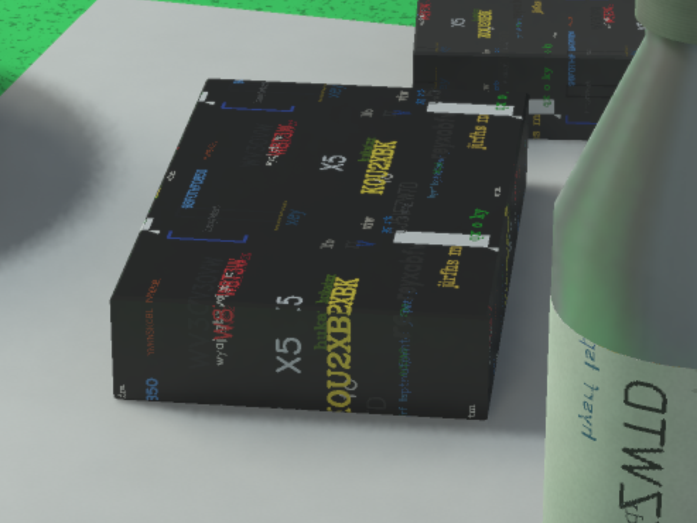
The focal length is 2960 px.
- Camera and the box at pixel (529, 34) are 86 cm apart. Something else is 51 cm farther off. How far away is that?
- 137 cm
